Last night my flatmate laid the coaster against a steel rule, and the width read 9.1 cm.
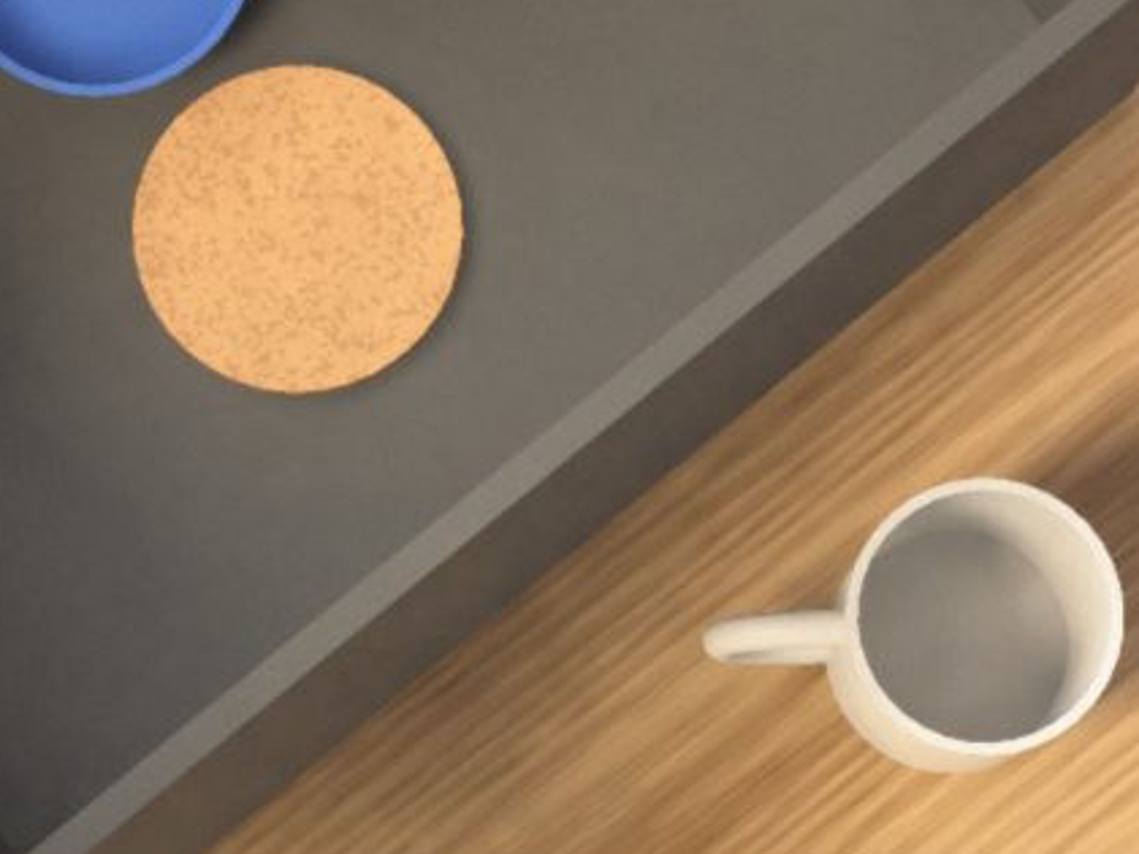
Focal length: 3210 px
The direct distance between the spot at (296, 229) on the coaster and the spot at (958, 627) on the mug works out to 21.4 cm.
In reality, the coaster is 9.1 cm wide.
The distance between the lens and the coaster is 89 cm.
